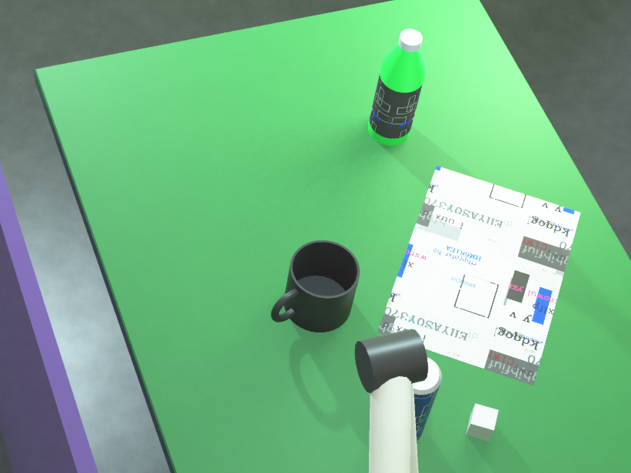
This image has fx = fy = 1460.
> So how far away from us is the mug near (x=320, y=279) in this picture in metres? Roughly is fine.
1.9
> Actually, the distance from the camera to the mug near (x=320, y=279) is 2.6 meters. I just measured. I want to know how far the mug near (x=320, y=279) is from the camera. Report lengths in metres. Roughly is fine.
2.6
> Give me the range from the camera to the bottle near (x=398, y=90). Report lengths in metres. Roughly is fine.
2.7
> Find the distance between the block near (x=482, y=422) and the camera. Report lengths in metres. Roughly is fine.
2.4
